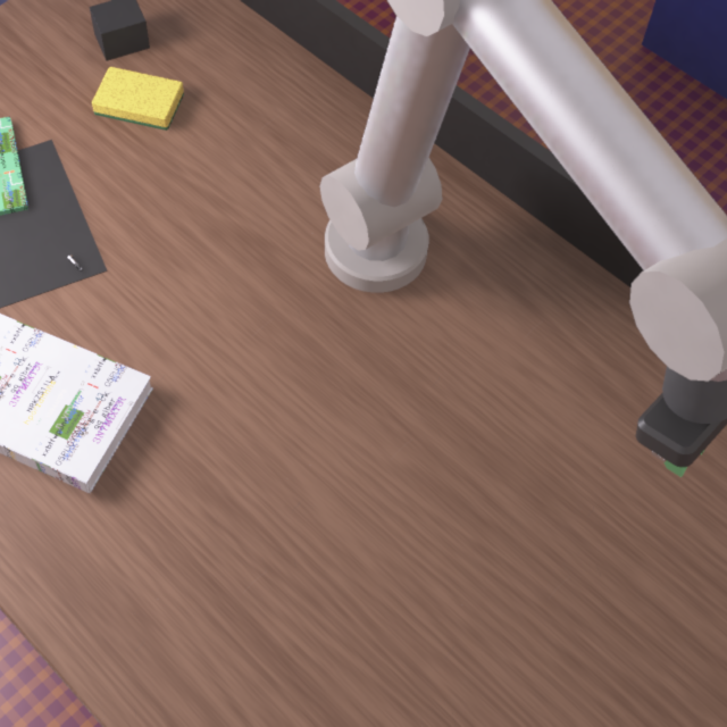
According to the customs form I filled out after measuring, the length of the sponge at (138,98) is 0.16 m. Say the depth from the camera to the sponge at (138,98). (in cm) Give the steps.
Actual size ≈ 16.0 cm (as stated)
Edges: (98, 89), (177, 107)
Size in the image = √((177 − 98)² + (107 − 89)²) = 81 px
Focal length ≈ 1240 px
Depth = focal length × actual size ÷ size in the image = 1240 × 16.0 ÷ 81 = 244.9 cm
